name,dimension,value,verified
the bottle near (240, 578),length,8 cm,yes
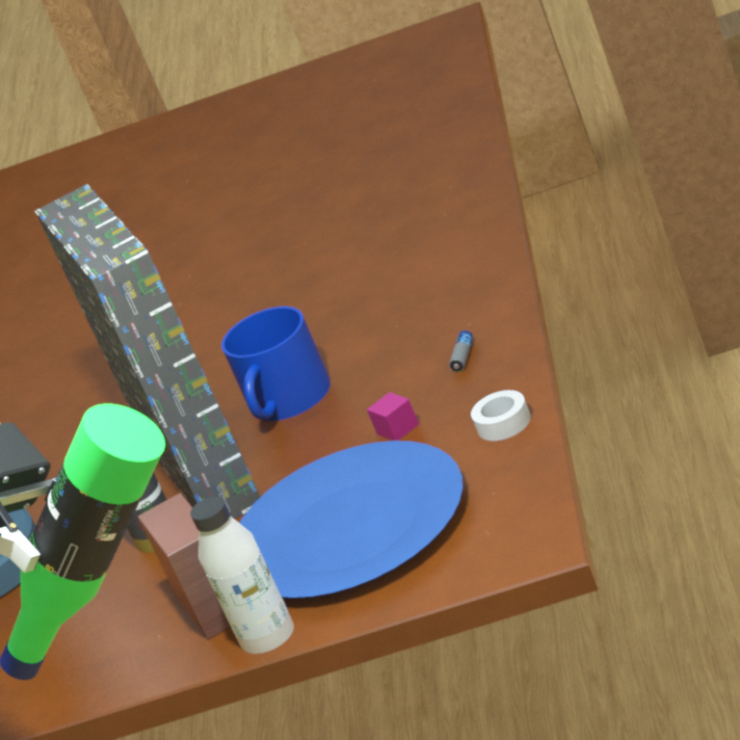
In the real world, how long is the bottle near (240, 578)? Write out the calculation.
Real size ≈ 8.0 cm (your figure)
So the length is 8.0 cm.
